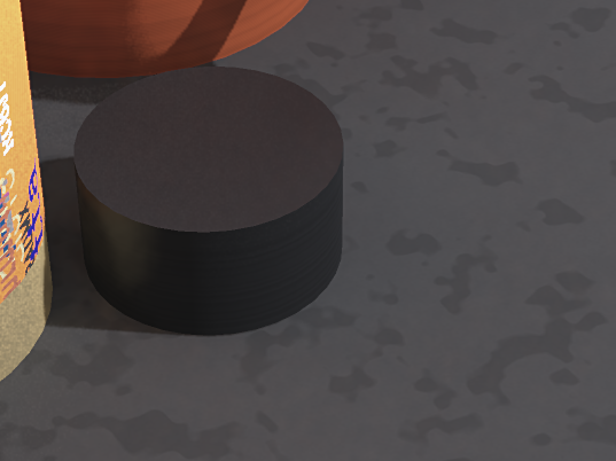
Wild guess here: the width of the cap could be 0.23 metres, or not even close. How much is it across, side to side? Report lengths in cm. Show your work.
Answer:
Distance ≈ 30.4 cm
Edge pixels: (78, 201), (342, 201)
Size in pixels = 342 − 78 = 264 px
Focal length ≈ 1900 px
True size = distance × size in pixels ÷ focal length = 30.4 × 264 ÷ 1900 = 4.2 cm
